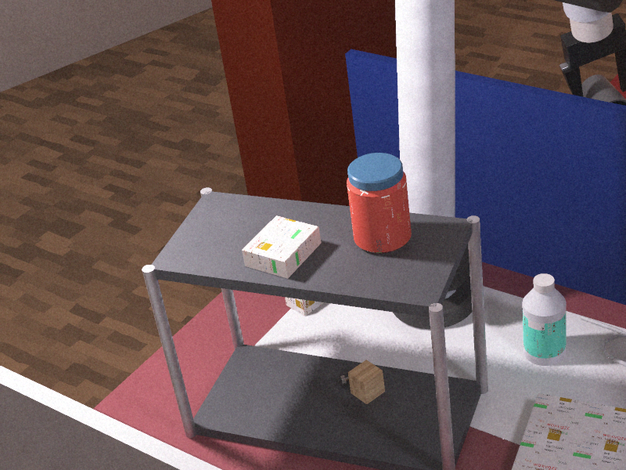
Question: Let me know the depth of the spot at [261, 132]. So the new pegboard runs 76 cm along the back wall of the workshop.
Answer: Around 285 cm.

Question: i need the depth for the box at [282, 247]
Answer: Around 150 cm.

